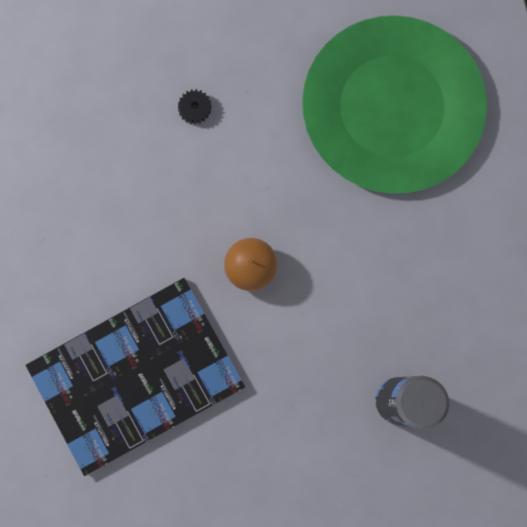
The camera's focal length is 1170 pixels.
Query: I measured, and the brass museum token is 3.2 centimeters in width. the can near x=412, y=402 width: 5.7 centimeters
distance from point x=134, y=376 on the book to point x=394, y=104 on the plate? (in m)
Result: It comes to 0.487 m.
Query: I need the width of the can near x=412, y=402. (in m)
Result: 0.057 m wide.
